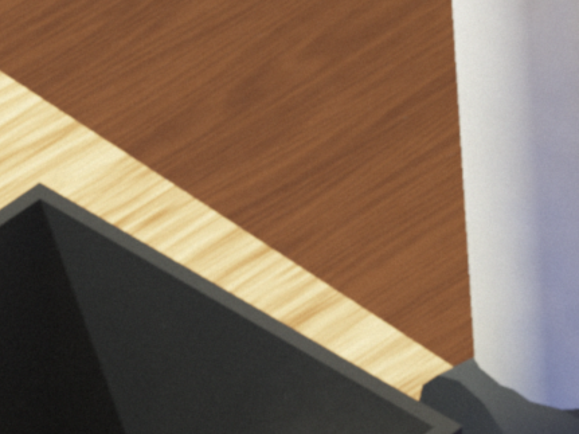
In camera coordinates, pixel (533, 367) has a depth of 2.83 metres.
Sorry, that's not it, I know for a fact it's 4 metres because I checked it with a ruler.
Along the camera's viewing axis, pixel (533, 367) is 4 metres out.
